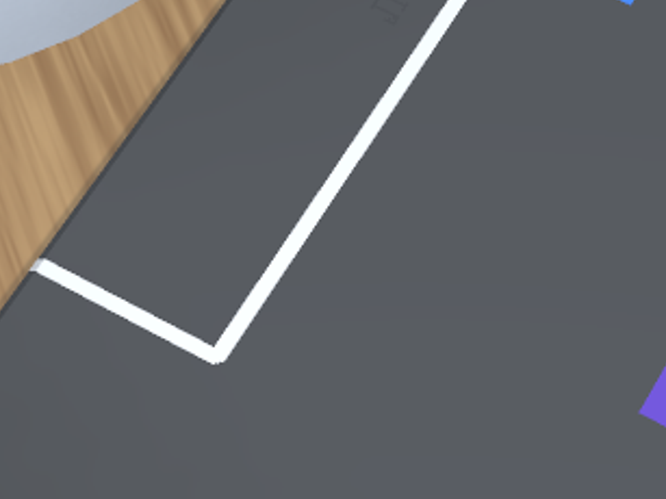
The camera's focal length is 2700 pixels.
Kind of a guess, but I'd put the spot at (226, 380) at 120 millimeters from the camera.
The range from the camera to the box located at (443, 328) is 232 millimeters.
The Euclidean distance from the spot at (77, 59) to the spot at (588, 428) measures 79 millimeters.
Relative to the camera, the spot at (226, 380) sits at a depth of 229 millimeters.
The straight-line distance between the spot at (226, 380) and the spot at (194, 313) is 7 millimeters.
